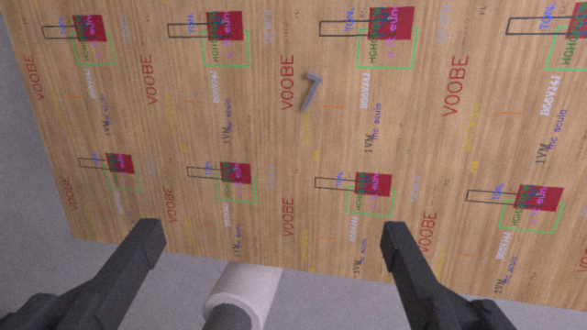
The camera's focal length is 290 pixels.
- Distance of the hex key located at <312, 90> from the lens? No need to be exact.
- I'd estimate 29 cm.
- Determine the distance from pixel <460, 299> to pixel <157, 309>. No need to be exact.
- Roughly 170 cm in a straight line.
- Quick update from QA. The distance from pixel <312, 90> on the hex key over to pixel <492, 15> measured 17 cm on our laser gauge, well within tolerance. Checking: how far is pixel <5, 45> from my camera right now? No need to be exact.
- That's 117 cm.
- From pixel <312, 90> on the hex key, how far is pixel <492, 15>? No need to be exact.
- It comes to 17 cm.
